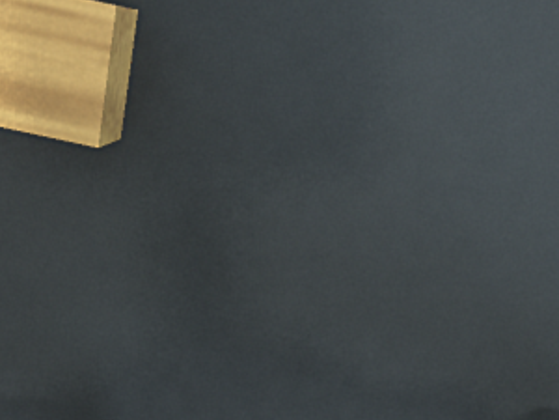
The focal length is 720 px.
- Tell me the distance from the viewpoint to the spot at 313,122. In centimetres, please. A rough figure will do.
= 12
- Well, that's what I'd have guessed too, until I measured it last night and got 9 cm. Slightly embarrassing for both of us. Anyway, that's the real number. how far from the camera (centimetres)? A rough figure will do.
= 9
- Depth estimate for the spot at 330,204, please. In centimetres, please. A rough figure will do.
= 9
